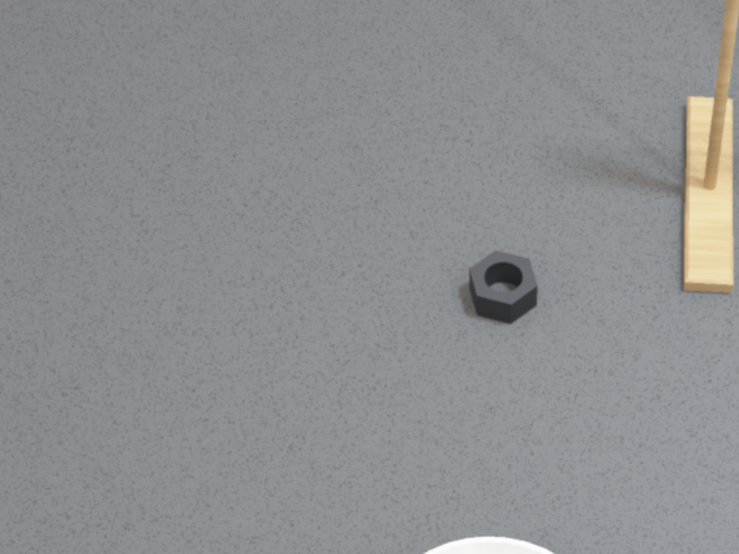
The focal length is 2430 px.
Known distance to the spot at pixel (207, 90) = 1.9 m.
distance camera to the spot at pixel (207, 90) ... 1.9 m
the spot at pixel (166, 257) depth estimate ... 1.8 m
